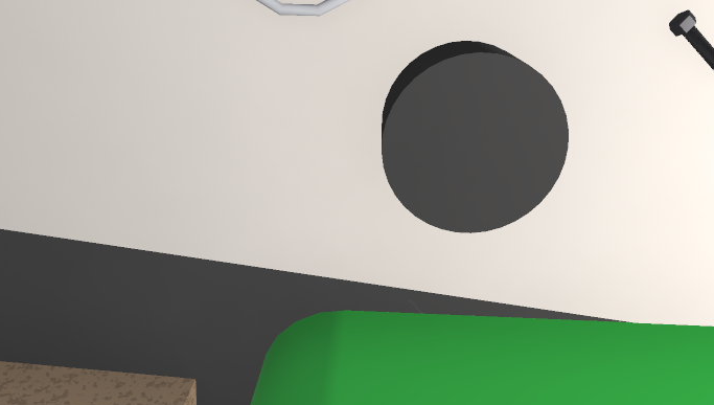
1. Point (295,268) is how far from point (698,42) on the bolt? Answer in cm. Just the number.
15.4
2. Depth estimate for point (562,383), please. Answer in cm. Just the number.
16.8
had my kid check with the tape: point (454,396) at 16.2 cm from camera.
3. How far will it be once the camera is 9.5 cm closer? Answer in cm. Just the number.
6.7
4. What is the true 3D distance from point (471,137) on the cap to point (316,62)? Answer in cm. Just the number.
5.6
